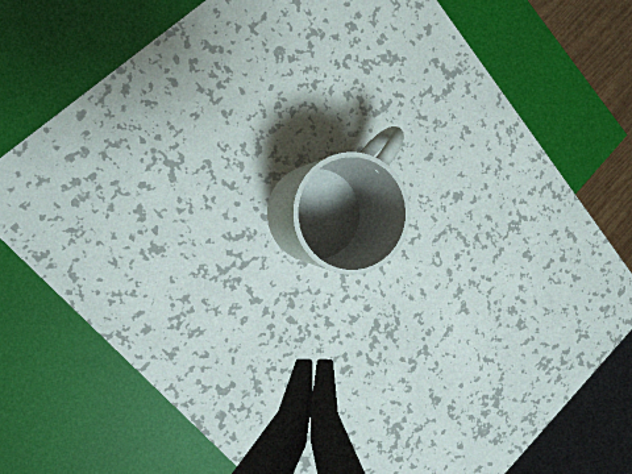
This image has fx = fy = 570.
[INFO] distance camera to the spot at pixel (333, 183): 0.44 meters
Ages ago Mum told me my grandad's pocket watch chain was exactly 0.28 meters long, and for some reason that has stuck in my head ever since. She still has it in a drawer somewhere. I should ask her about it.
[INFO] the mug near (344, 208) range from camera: 0.44 meters
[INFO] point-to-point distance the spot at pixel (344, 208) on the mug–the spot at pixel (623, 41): 1.43 meters
